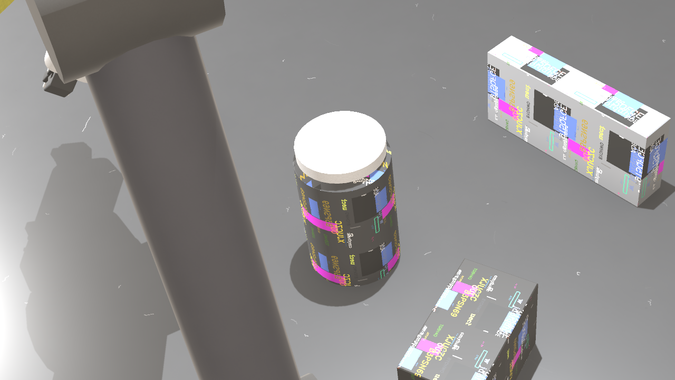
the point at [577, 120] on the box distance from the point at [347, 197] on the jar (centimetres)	25.9
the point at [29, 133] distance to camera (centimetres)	118.1
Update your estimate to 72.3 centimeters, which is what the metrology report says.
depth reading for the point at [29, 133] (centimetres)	72.3
